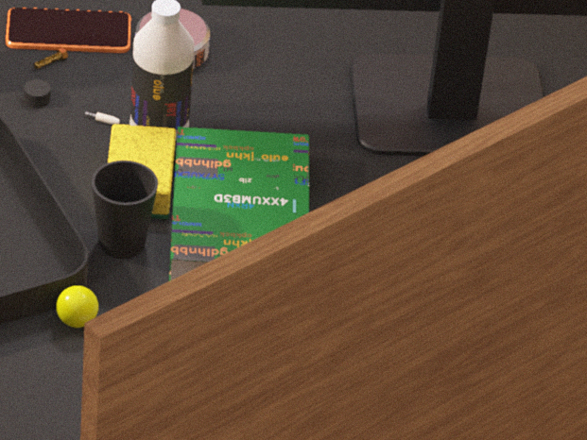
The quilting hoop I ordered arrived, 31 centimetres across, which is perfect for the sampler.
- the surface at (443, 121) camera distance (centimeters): 322
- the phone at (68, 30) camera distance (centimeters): 329
